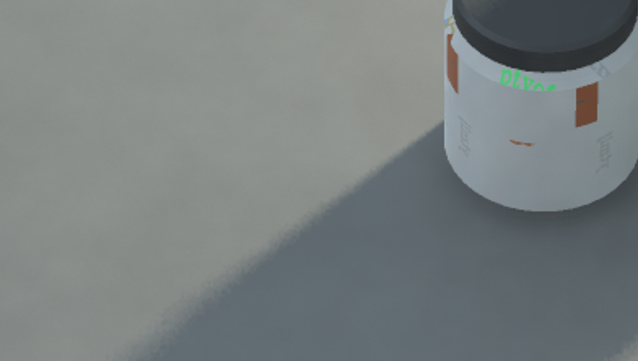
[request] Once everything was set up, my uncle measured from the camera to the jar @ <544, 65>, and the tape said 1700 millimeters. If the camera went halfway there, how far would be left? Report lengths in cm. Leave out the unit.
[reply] 85
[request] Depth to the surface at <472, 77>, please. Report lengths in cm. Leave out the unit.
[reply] 172
